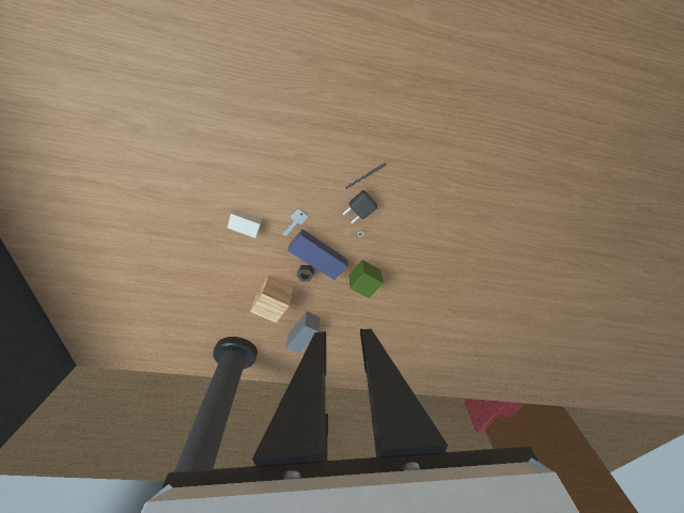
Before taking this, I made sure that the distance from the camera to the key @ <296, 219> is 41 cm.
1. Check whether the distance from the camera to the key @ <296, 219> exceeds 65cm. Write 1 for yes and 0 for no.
0
